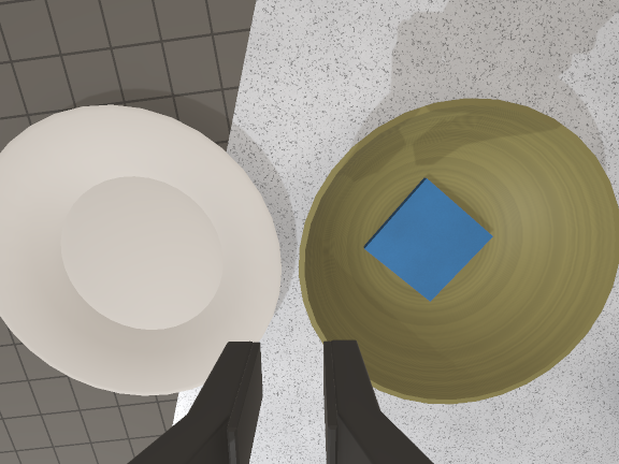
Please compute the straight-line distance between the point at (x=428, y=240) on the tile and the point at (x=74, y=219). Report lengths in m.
I'd say 0.221 m.
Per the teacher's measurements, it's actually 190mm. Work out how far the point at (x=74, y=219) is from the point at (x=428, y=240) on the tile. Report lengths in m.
It comes to 0.19 m.
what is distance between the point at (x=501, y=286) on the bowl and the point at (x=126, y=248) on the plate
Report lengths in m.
0.207 m
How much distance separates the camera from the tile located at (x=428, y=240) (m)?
Depth: 0.184 m.
